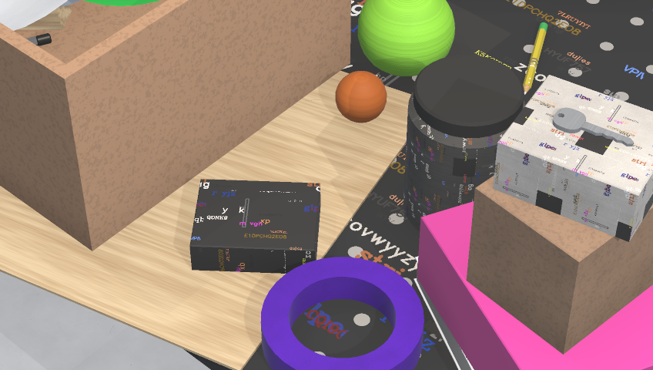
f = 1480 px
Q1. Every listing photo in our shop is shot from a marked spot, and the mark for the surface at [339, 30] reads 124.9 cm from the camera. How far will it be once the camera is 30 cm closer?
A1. 94.9 cm

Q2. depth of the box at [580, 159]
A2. about 88.4 cm

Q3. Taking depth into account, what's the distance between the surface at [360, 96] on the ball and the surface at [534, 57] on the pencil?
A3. about 18 cm

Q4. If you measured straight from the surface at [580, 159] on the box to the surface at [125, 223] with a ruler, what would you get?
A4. about 40.3 cm

